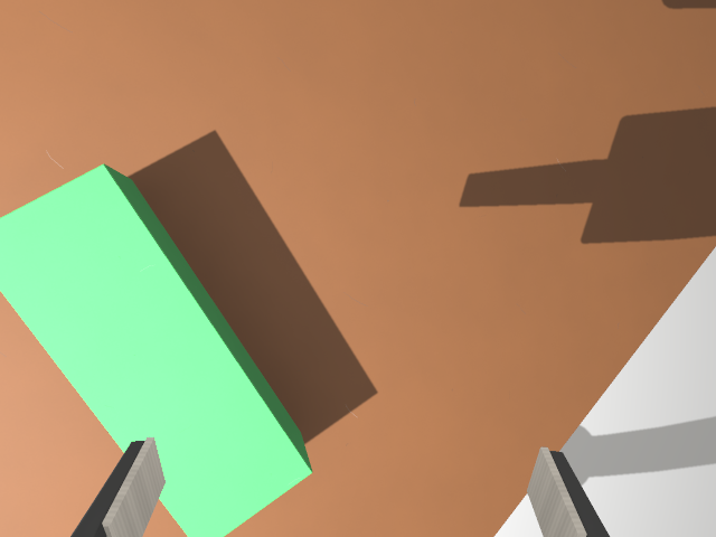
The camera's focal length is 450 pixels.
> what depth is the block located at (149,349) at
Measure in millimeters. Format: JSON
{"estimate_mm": 181}
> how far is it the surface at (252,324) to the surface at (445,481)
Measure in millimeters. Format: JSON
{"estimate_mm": 148}
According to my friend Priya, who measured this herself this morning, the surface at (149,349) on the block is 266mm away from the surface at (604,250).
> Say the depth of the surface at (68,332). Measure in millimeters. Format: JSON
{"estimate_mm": 173}
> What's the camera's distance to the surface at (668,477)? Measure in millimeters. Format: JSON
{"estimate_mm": 1105}
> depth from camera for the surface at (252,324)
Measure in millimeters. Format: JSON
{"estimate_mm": 234}
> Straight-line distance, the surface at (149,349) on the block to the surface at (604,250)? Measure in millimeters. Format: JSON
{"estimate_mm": 266}
